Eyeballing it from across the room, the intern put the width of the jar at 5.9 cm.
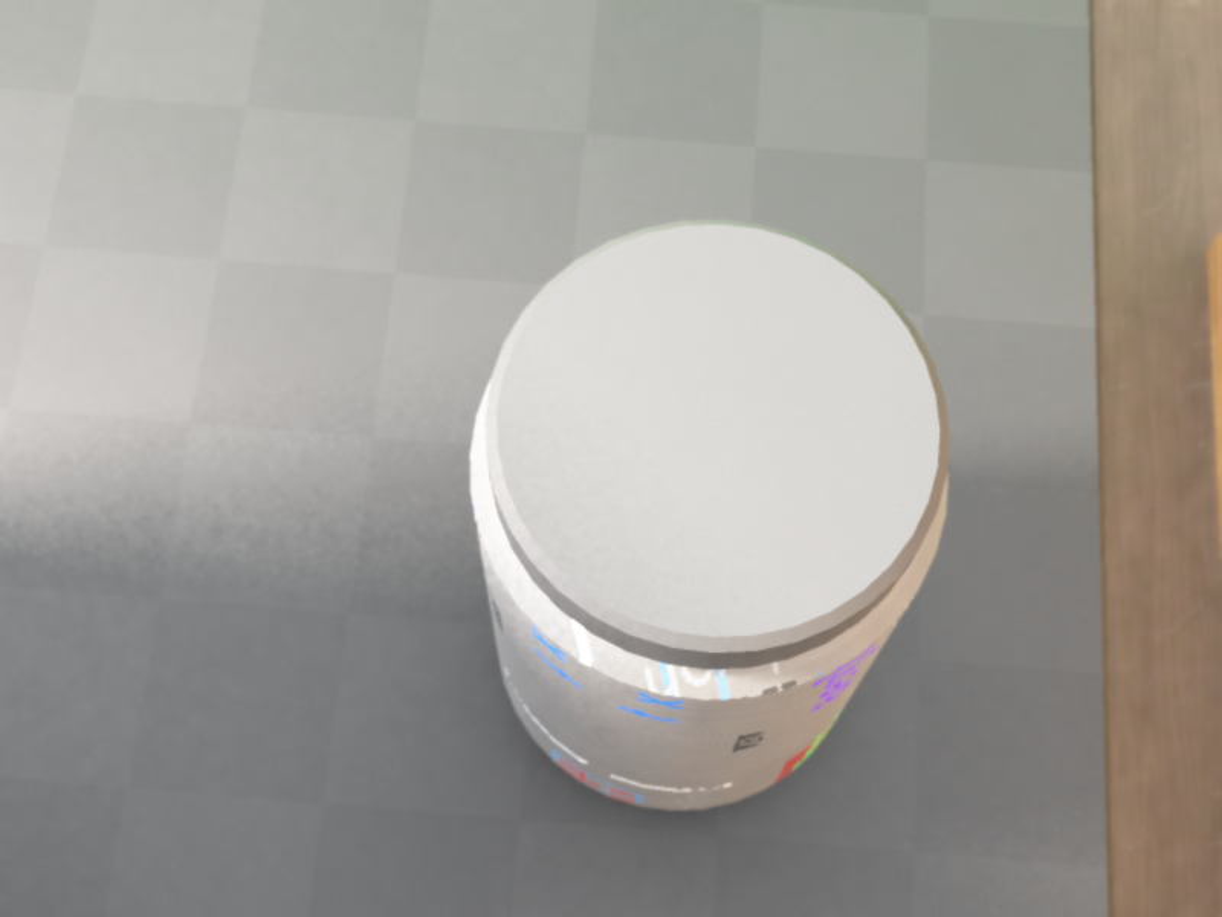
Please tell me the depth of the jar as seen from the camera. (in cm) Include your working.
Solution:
Physical span ~ 7.9 cm
Opposite edges: (490, 379), (889, 632)
Apparent span = sqrt((889 - 490)**2 + (632 - 379)**2) = 472 px
Focal length ~ 1770 px
Distance from the camera = focal length * physical span / apparent span = 1770 * 7.9 / 472 = 29.6 cm
